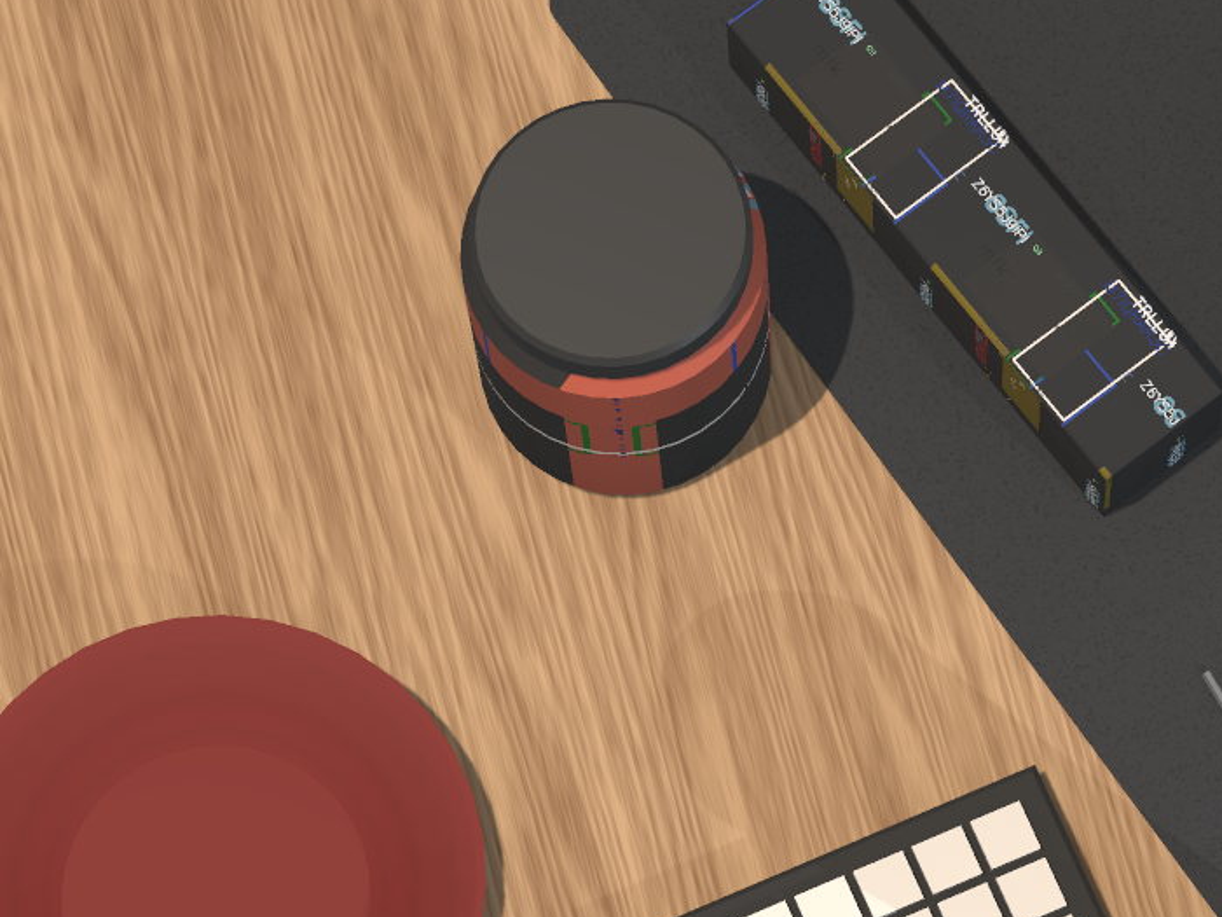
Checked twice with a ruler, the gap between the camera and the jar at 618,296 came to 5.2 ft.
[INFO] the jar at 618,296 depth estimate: 5.2 ft.
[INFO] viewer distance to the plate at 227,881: 5.4 ft.
